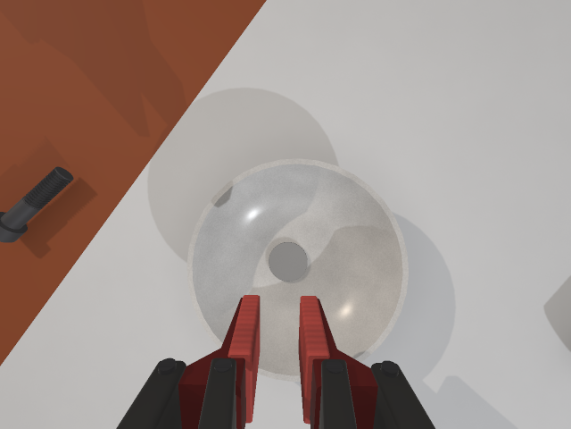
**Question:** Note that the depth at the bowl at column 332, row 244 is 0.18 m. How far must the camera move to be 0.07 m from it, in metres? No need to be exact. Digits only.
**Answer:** 0.11

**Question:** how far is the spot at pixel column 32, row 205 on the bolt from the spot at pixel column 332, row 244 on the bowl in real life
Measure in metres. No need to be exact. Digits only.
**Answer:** 0.19

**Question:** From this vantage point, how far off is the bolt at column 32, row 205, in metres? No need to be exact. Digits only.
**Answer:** 0.18

